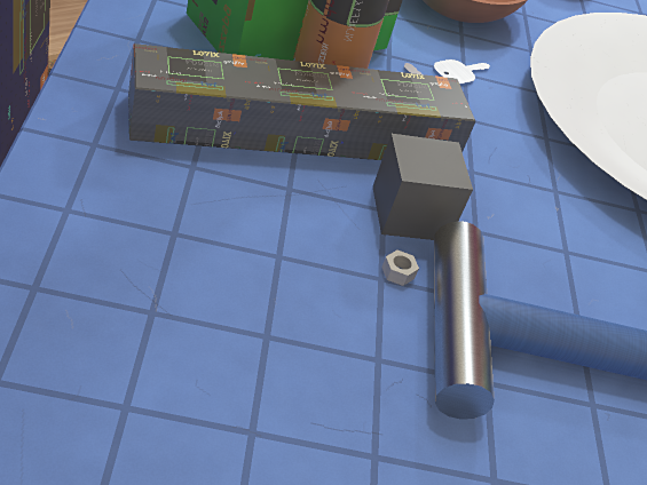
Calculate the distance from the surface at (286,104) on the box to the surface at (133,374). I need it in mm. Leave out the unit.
186
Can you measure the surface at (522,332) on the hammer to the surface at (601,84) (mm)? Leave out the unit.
297
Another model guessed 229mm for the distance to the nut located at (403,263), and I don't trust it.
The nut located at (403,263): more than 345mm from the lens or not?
yes
